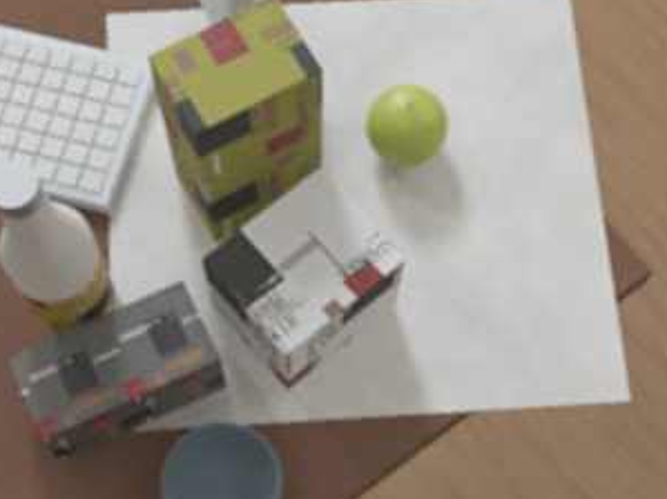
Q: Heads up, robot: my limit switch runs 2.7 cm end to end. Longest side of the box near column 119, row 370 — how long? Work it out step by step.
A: Distance ≈ 81.3 cm
Opposite edges: (31, 411), (205, 331)
Size in pixels = √((205 - 31)² + (411 - 331)²) = 192 px
Focal length ≈ 1200 px
Physical size = distance · size in pixels / focal length = 81.3 · 192 / 1200 = 13.0 cm
